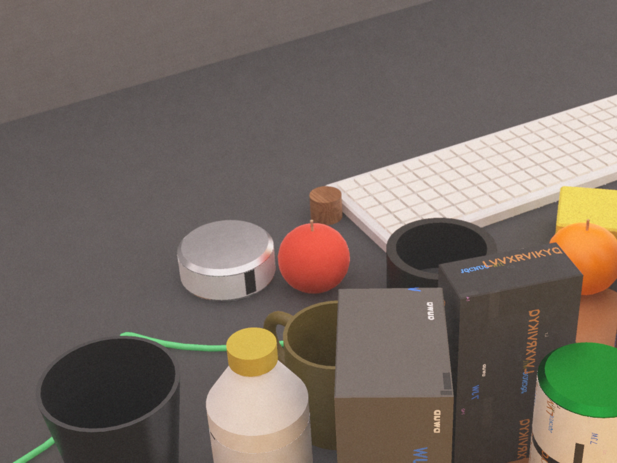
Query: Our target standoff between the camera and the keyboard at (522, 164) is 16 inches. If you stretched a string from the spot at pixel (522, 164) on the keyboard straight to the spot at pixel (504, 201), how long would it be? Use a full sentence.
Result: From the spot at pixel (522, 164) on the keyboard to the spot at pixel (504, 201) it is 2.8 inches.
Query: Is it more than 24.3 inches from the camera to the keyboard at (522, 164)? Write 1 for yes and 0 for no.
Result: 1
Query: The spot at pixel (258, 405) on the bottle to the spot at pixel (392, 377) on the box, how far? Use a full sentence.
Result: A string stretched from the spot at pixel (258, 405) on the bottle to the spot at pixel (392, 377) on the box would measure 3.5 inches.
